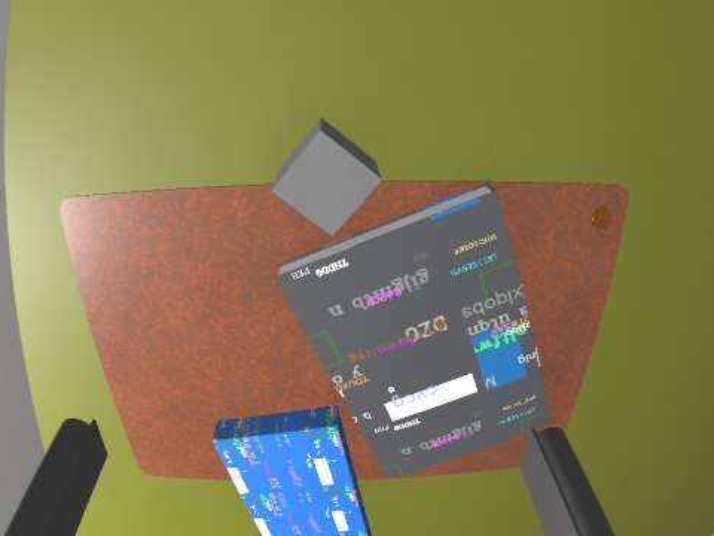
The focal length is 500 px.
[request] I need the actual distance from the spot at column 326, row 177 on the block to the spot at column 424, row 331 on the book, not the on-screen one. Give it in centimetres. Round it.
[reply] 15
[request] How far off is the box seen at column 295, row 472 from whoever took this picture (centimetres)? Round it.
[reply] 43
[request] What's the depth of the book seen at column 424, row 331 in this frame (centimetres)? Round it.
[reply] 37
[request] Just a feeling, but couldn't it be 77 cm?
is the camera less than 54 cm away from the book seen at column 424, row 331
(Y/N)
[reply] Y
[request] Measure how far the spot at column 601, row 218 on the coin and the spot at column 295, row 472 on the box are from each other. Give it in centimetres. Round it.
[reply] 35
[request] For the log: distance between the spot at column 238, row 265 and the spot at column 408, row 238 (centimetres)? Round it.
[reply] 13
